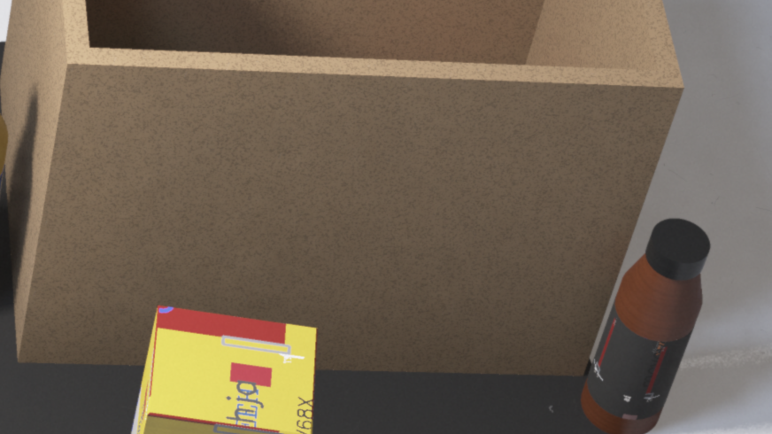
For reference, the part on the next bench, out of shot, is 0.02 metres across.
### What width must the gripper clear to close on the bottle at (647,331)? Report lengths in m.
About 0.04 metres

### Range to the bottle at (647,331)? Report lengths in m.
About 1.73 metres

